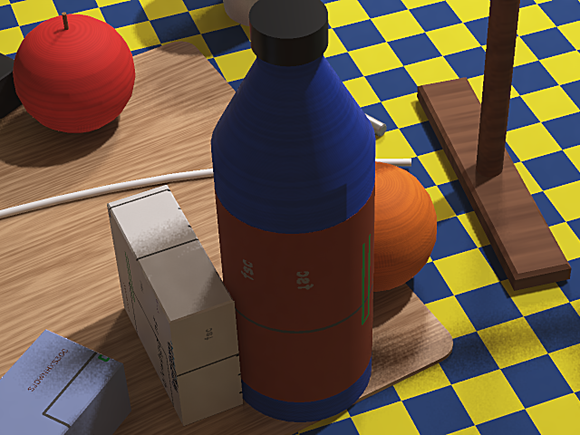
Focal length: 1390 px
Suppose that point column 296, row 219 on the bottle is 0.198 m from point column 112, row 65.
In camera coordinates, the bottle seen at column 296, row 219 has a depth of 0.444 m.
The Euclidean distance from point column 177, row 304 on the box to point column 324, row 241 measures 0.062 m.
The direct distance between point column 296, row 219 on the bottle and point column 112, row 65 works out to 0.198 m.
